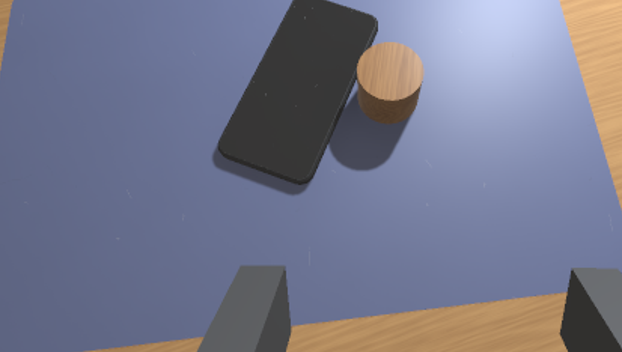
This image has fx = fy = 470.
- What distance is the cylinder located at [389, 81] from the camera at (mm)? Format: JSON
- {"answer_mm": 294}
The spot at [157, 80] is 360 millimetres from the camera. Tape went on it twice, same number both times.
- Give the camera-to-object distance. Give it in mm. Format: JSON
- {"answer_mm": 360}
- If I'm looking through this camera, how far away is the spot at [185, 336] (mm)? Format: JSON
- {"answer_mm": 300}
